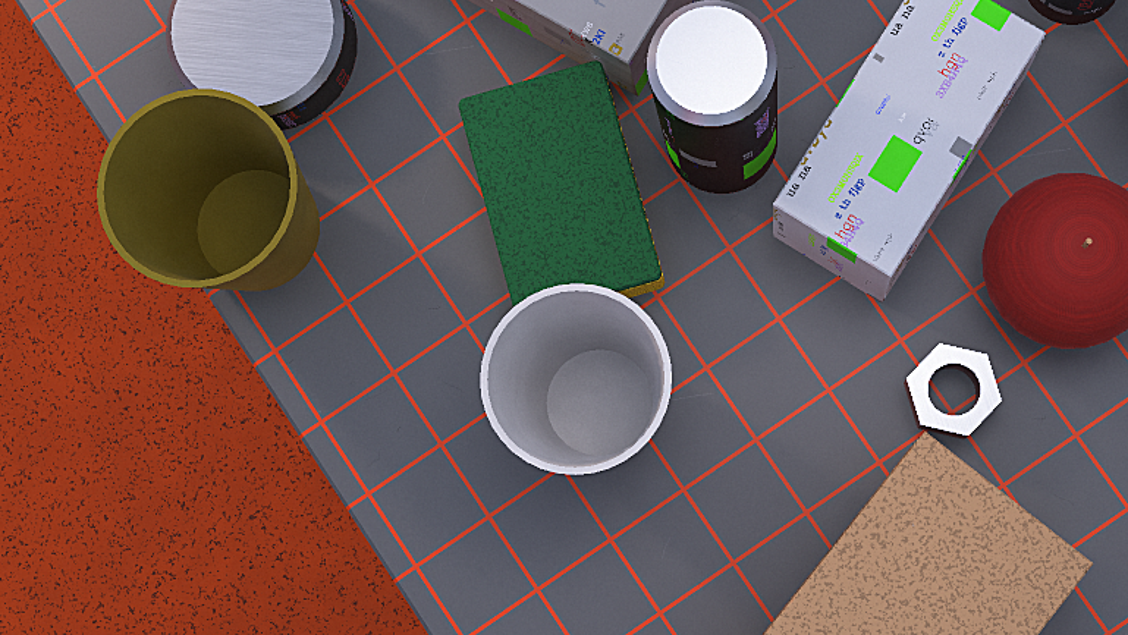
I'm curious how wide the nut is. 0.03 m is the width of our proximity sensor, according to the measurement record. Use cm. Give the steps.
Distance ≈ 81.3 cm
Edge pixels: (917, 427), (986, 355)
Size in the image = √((986 - 917)² + (427 - 355)²) = 100 px
Focal length ≈ 1780 px
Real size = distance · size in the image / focal length = 81.3 · 100 / 1780 = 4.6 cm
